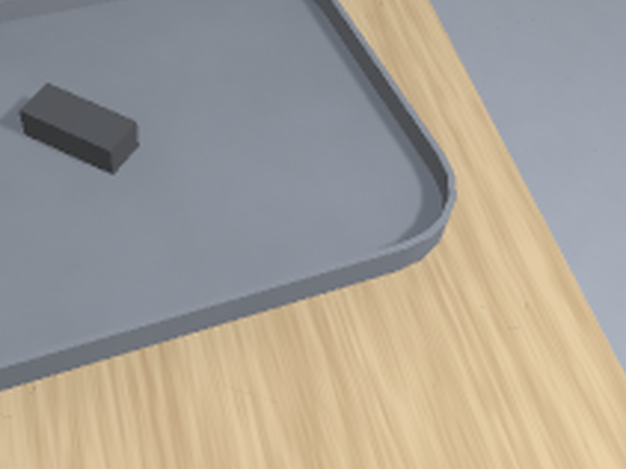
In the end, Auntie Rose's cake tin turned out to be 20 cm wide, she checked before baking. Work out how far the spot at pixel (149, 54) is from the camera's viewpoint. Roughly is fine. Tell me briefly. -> The distance from the camera to the spot at pixel (149, 54) is 40 cm.
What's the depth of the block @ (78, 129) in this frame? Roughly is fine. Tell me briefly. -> Measured from the camera, the block @ (78, 129) is 35 cm away.
